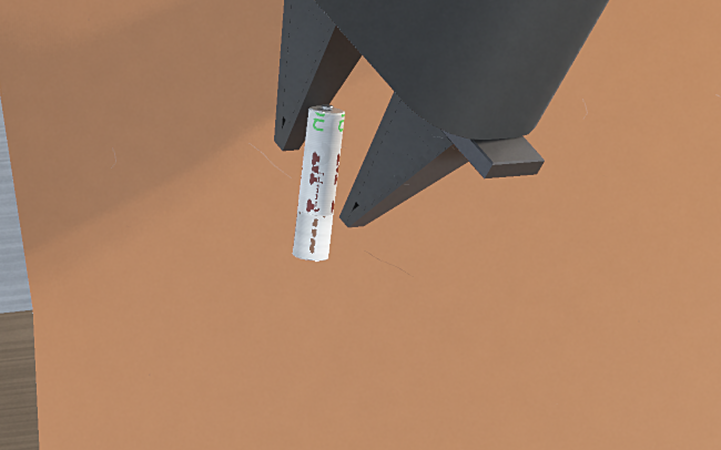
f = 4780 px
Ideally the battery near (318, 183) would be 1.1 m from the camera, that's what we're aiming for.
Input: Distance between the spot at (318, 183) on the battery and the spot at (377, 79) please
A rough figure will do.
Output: about 0.2 m
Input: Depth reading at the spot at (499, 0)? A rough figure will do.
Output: about 1.3 m
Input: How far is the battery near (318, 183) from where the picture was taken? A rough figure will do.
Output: about 1.4 m
